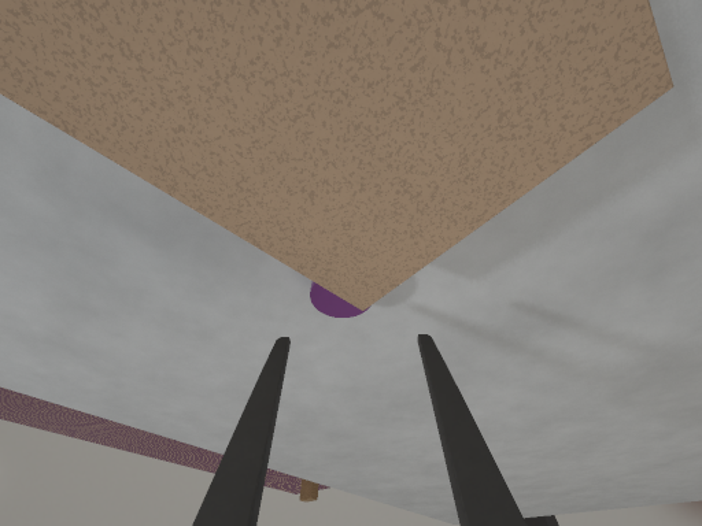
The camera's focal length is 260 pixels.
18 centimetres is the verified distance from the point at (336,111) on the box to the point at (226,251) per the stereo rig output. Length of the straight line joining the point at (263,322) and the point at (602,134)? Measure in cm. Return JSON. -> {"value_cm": 29.9}
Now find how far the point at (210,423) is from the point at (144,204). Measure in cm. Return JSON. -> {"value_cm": 44.4}
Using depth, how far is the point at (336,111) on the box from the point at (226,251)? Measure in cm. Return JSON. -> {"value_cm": 18}
